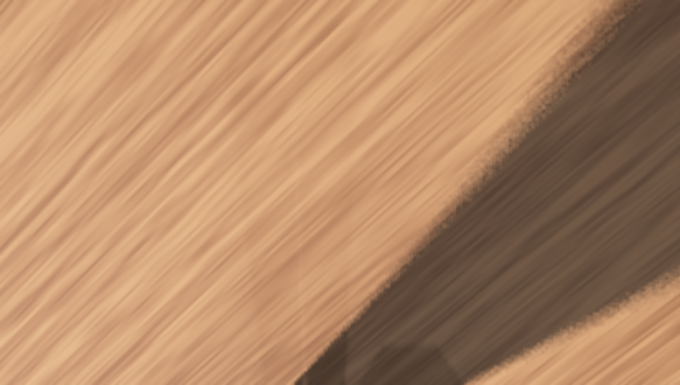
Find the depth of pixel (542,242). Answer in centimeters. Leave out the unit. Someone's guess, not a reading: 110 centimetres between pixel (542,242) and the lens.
12.5

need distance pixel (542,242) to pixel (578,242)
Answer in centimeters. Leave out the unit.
0.5

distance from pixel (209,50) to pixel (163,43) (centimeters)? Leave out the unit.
0.6

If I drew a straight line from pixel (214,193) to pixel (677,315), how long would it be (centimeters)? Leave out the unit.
6.4

